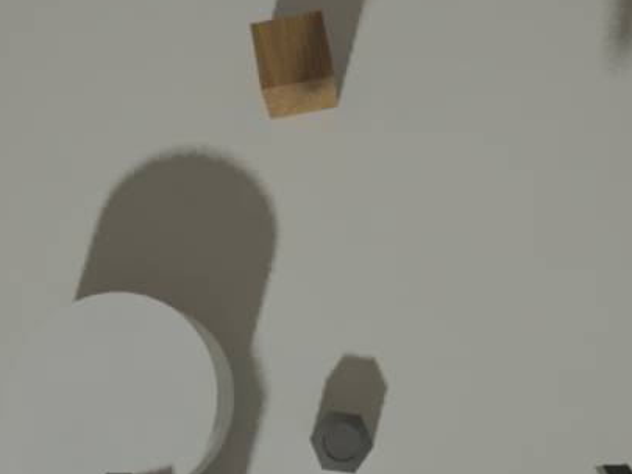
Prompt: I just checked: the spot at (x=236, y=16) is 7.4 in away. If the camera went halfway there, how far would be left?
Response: Going by the figure you gave, it's 3.7 in.

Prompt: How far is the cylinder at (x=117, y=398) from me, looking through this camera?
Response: The camera is 5.8 in from the cylinder at (x=117, y=398).

